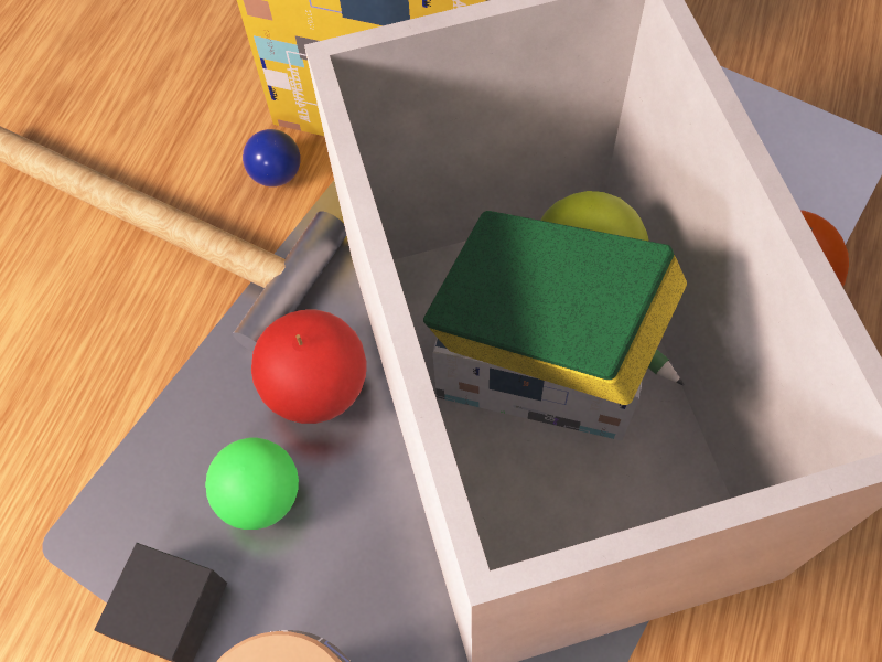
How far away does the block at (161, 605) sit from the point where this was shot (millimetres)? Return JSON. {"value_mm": 552}
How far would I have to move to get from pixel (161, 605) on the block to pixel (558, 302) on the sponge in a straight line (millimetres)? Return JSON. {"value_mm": 292}
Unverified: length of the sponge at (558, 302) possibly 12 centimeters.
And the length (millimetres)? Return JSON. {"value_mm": 116}
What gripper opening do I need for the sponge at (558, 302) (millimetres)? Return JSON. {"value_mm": 78}
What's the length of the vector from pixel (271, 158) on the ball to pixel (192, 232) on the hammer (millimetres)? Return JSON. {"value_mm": 79}
